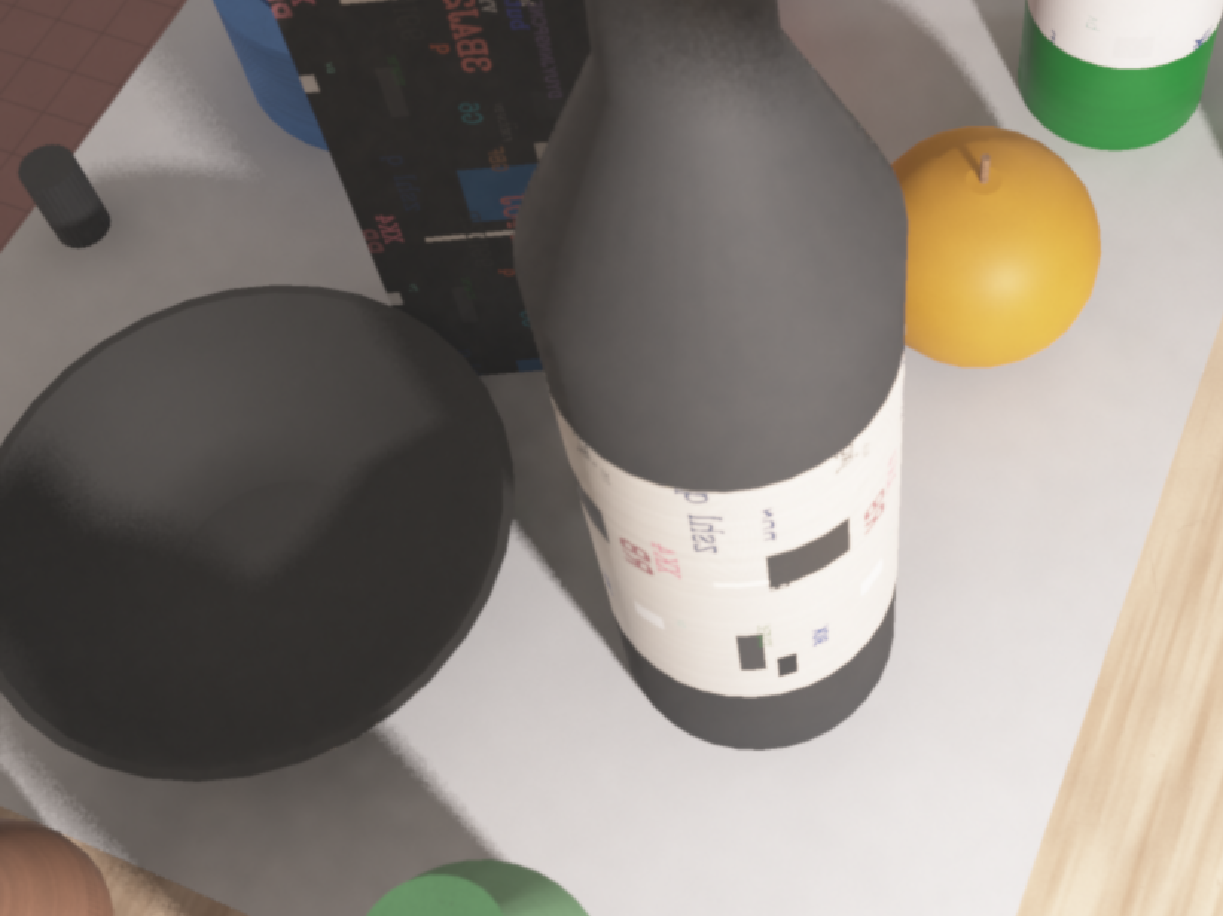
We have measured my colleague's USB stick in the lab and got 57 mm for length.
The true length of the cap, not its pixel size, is 35 mm.
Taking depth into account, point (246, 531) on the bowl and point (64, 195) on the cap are 127 mm apart.
